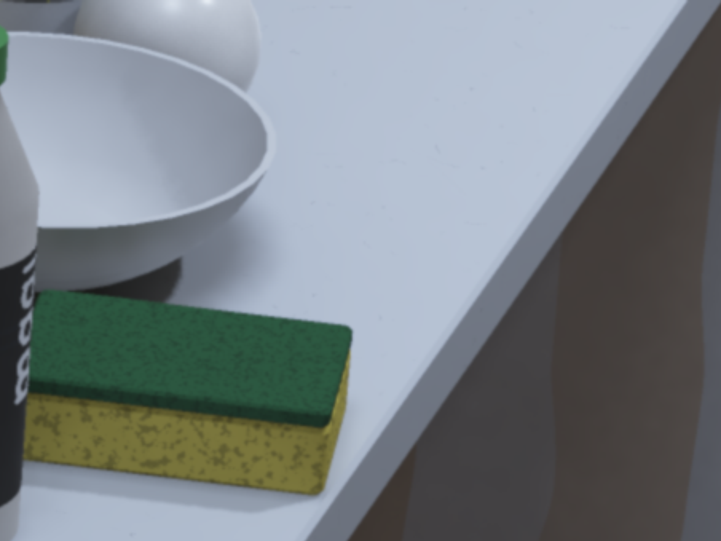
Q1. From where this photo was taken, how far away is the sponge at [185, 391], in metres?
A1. approx. 2.09 meters

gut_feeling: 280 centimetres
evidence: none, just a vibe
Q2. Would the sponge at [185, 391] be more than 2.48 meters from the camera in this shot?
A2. no

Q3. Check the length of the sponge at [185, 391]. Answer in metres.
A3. approx. 0.1 meters

